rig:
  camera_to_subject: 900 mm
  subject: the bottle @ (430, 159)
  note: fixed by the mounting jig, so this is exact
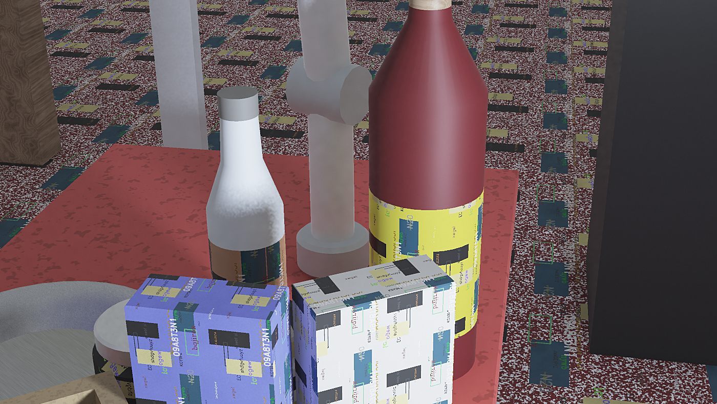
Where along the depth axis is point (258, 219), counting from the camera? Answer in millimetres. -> 952 millimeters
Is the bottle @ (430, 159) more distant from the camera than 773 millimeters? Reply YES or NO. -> YES
